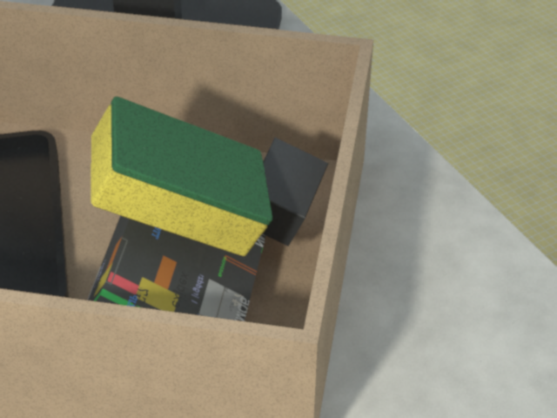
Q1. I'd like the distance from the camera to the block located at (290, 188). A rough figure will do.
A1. That's 78cm.

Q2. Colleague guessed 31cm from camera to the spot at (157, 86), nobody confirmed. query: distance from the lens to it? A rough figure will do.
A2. Approximately 90cm.

